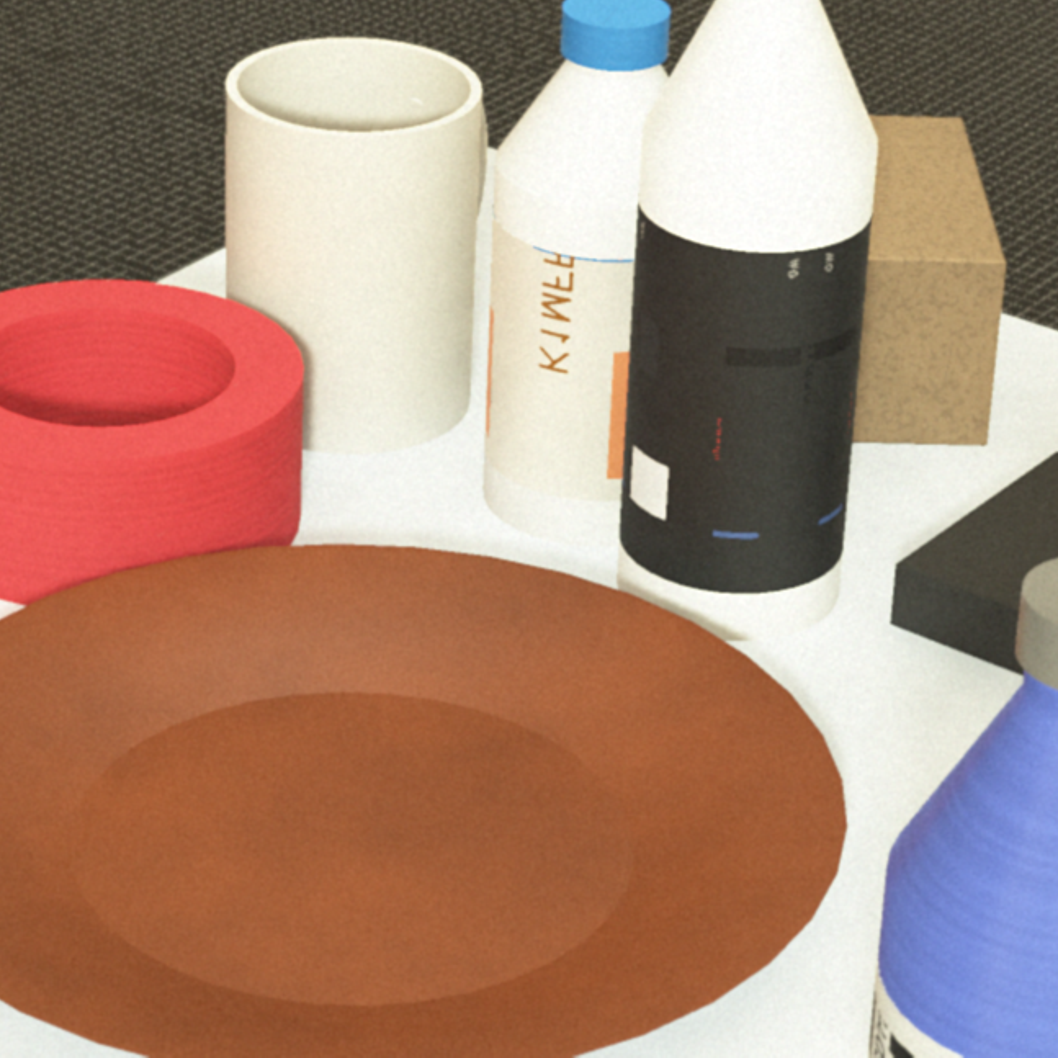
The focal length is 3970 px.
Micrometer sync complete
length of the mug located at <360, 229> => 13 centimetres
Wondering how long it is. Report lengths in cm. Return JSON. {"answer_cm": 13}
